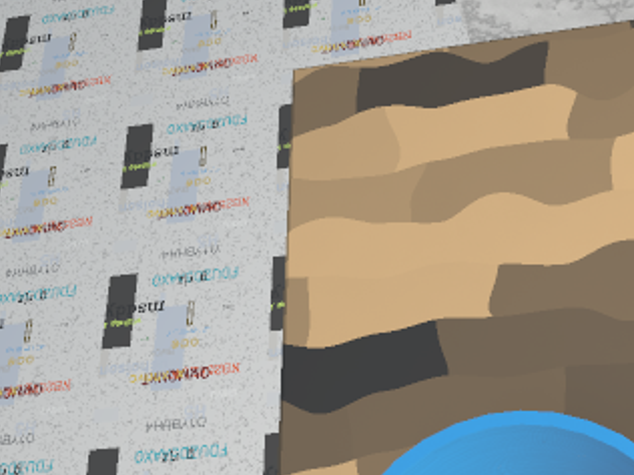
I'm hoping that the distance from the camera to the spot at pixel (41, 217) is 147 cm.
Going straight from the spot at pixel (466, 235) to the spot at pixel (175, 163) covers 105 cm.
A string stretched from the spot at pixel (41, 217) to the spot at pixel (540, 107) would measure 115 cm.
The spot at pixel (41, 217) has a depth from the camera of 133 cm.
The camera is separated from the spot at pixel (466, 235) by 27 cm.
